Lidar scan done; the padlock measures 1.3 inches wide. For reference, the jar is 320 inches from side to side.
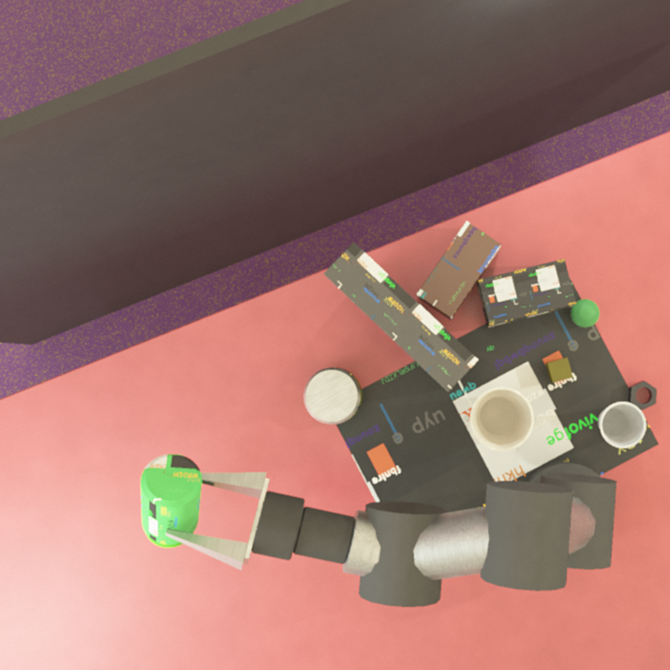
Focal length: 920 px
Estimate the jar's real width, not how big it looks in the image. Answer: 320 inches can't be right. It looks like about 2.6 inches.
